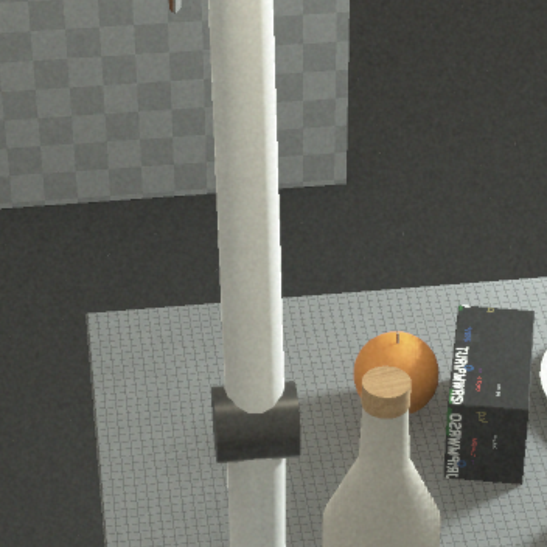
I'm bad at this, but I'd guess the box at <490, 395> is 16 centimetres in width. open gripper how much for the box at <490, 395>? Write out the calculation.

Distance from the camera ≈ 162.8 cm
Endpoints: (450, 391), (529, 397)
Apparent size = sqrt((529 - 450)^2 + (397 - 391)^2) = 79 px
Focal length ≈ 2110 px
True size = distance from the camera * apparent size / focal length = 162.8 * 79 / 2110 = 6.1 cm
